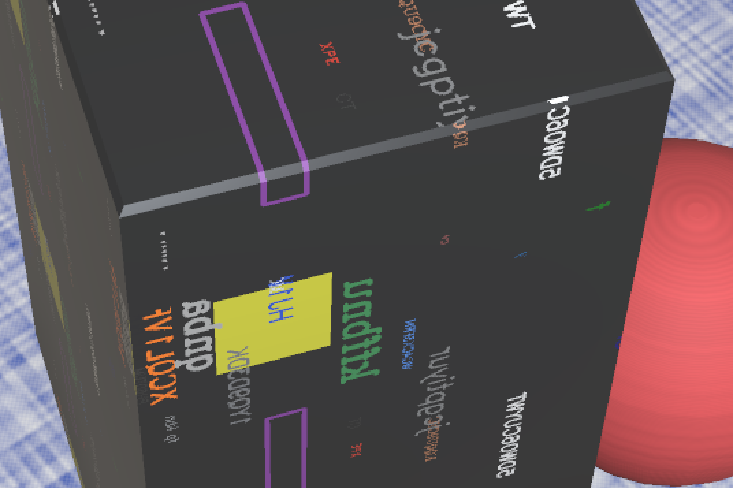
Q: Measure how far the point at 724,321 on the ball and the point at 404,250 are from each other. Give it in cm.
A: The segment joining the point at 724,321 on the ball and the point at 404,250 has a length of 11.4 cm.
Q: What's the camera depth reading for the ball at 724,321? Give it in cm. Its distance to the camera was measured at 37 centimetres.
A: Measured from the camera, the ball at 724,321 is 37 cm away.
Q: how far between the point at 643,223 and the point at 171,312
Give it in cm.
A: Measured in 3D, the distance from the point at 643,223 to the point at 171,312 is 5.6 cm.
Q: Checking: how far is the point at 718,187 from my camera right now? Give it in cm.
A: In camera coordinates, the point at 718,187 has a depth of 37.8 cm.
